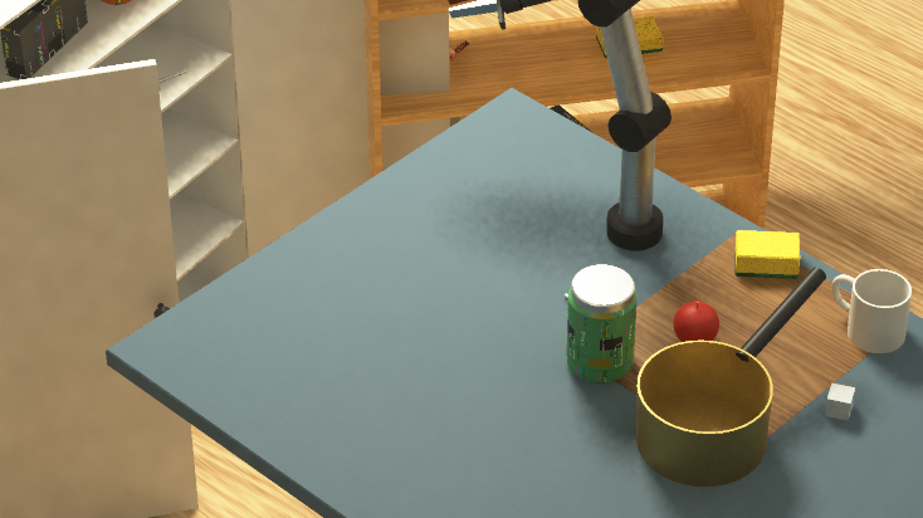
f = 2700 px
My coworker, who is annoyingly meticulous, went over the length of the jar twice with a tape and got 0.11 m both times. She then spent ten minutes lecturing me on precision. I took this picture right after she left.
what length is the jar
The answer is 0.11 m.

